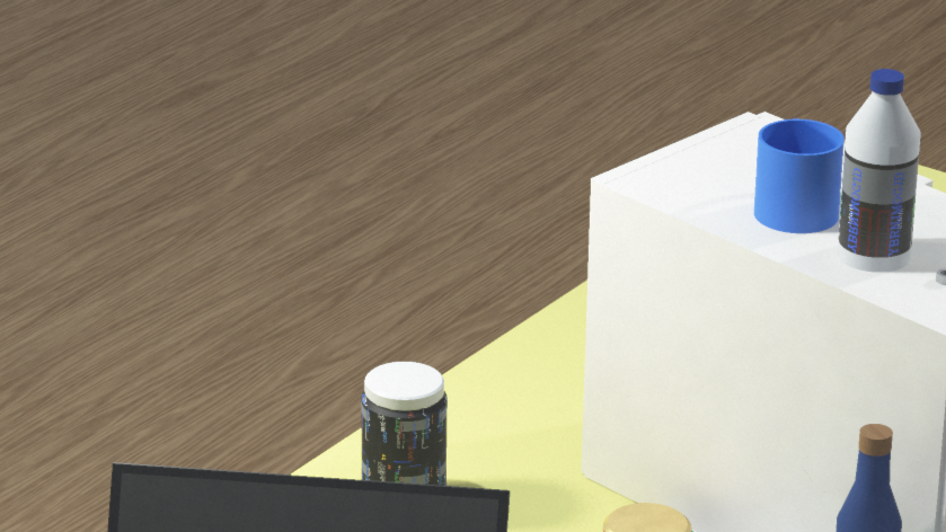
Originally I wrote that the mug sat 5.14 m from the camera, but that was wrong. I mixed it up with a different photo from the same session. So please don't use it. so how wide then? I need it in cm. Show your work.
Distance ≈ 358.9 cm
Edge pixels: (755, 173), (840, 178)
Size in pixels = √((840 − 755)² + (178 − 173)²) = 85 px
Focal length ≈ 3850 px
Physical size = distance × size in pixels / focal length = 358.9 × 85 / 3850 = 7.9 cm
